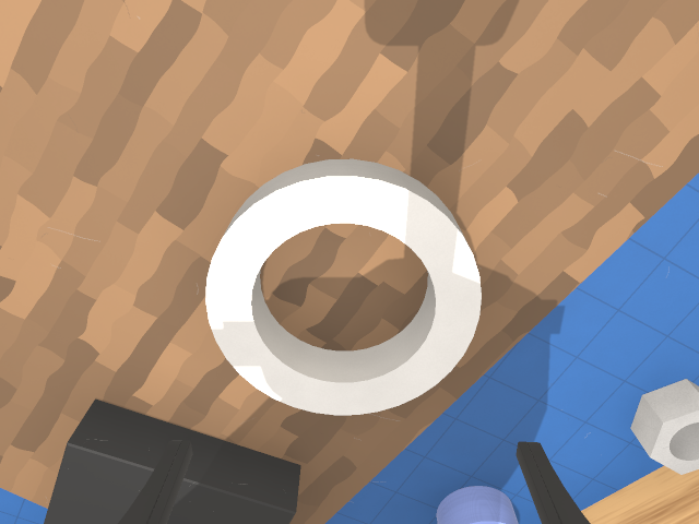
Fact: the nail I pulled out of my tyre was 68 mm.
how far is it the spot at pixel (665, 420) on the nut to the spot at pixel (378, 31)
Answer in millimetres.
220 mm
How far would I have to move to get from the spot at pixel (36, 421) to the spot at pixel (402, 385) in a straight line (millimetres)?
192 mm
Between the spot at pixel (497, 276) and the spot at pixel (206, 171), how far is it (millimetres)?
135 mm
